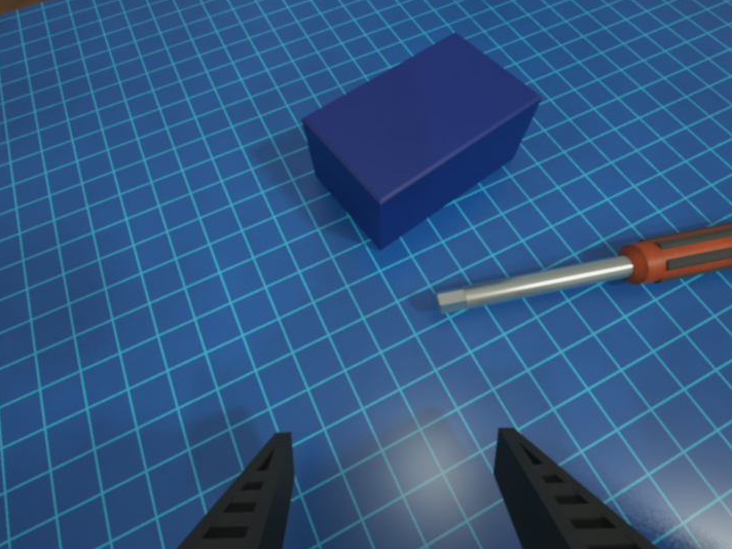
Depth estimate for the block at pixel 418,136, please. 13.6 cm.
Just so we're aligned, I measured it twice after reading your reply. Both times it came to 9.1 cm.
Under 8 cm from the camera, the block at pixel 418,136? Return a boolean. False
